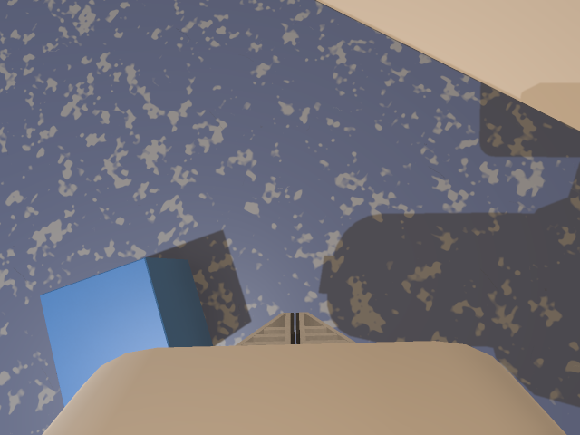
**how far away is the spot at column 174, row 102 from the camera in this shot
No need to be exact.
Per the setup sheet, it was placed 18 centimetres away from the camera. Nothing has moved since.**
18 centimetres

